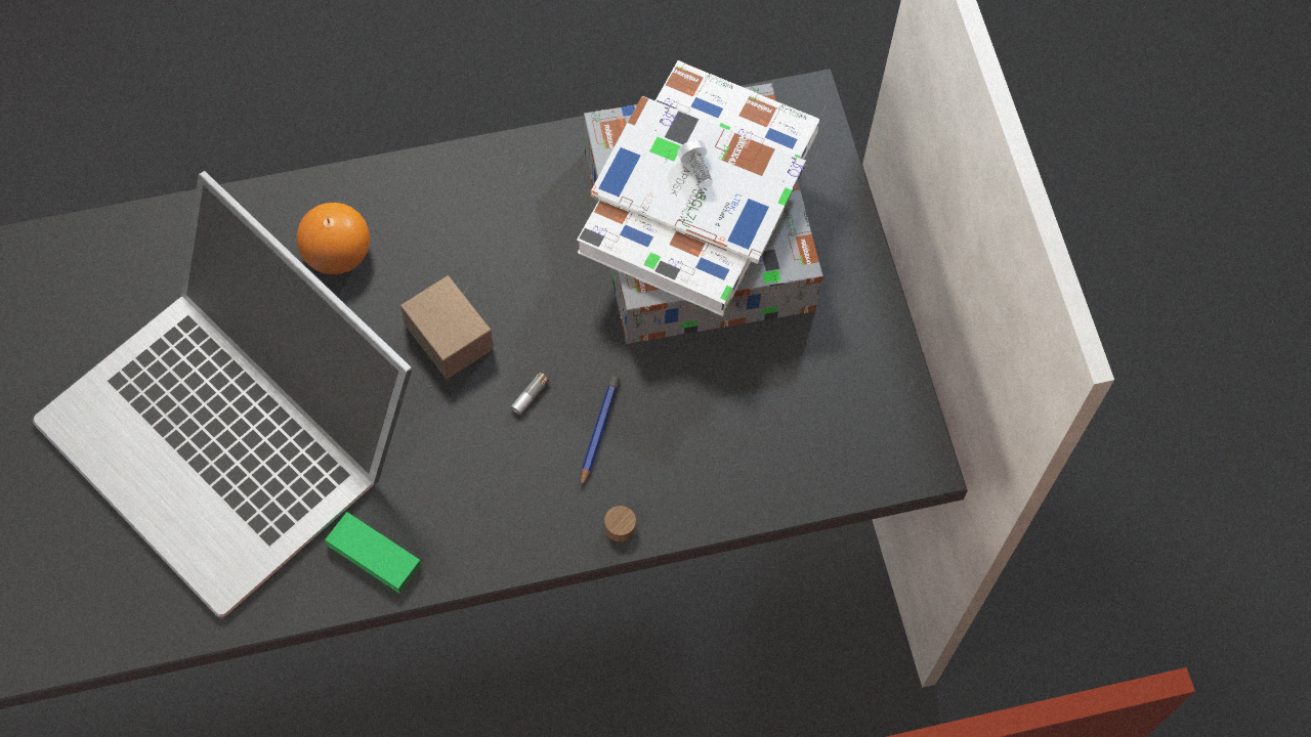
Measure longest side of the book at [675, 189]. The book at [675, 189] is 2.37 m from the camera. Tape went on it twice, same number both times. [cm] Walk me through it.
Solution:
Distance from the camera: about 237.0 cm, as given
Endpoints: (615, 145), (781, 212)
Apparent size = sqrt((781 - 615)^2 + (212 - 145)^2) = 179 px
Focal length: about 1910 px
Actual size = distance from the camera * apparent size / focal length = 237.0 * 179 / 1910 = 22.2 cm
